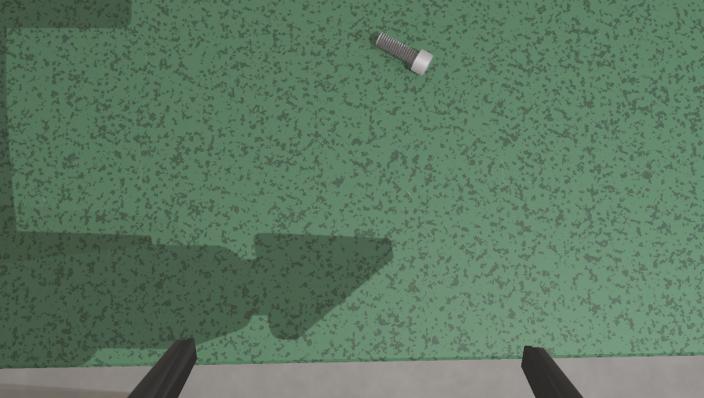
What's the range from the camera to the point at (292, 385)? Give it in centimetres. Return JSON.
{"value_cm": 86.1}
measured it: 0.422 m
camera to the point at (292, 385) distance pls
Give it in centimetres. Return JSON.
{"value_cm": 42.2}
